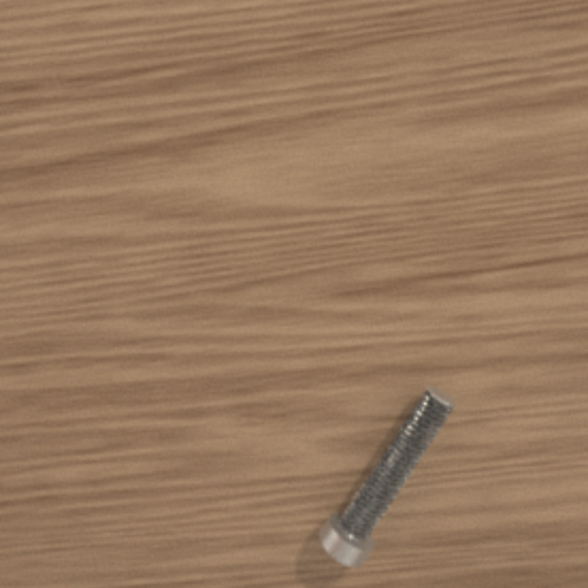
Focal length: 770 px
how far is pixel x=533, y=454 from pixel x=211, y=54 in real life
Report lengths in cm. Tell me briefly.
18 centimeters
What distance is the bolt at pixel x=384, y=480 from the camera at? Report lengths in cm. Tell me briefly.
I'd estimate 27 centimeters.
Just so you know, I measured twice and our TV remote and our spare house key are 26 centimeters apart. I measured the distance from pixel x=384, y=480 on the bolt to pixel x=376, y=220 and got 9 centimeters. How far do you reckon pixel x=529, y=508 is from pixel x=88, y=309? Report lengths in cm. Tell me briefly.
18 centimeters
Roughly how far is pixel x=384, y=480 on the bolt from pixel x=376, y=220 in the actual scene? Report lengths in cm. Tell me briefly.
You said it's 9 centimeters.
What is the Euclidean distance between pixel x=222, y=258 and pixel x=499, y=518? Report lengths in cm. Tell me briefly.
I get 14 centimeters.
